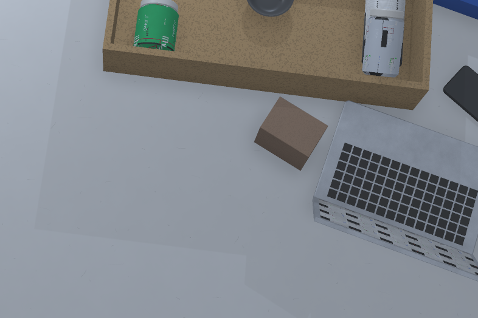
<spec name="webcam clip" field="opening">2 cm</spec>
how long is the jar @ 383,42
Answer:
12 cm.
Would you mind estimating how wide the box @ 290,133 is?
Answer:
10 cm.
